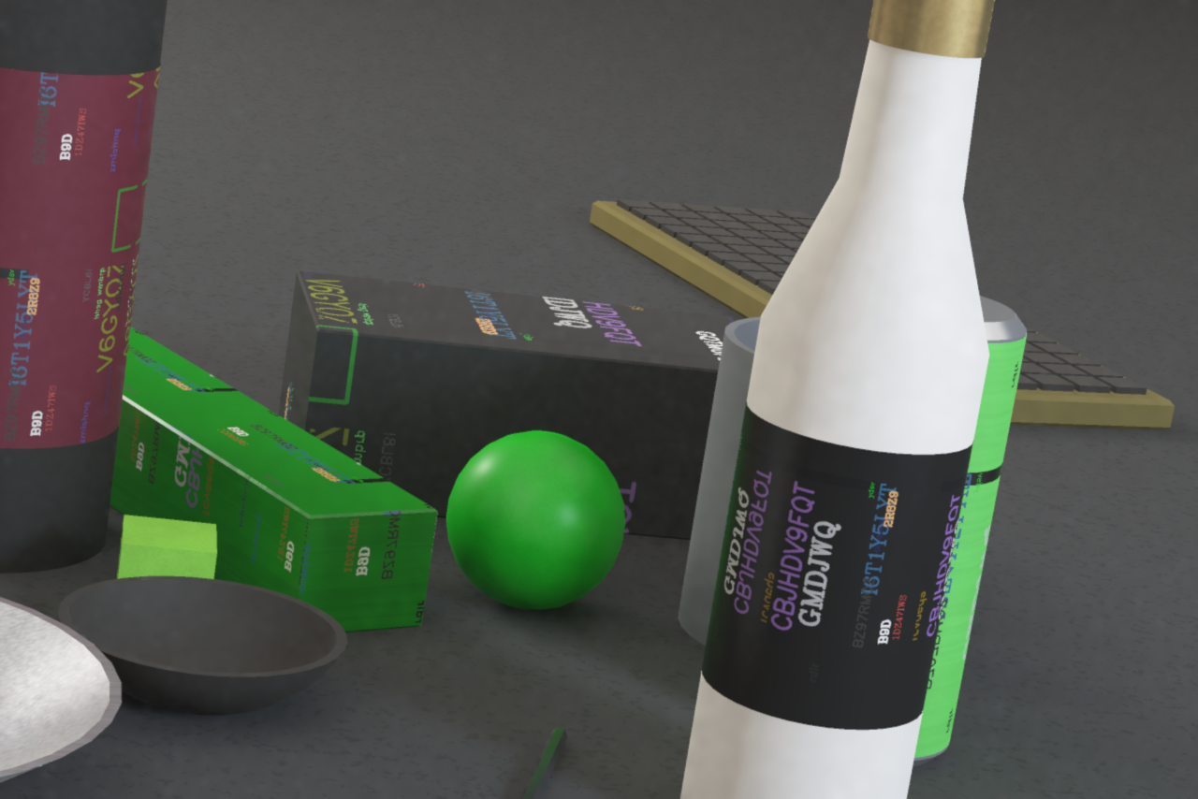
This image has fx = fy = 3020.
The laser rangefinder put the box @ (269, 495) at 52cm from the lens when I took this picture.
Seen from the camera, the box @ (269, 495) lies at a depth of 52cm.
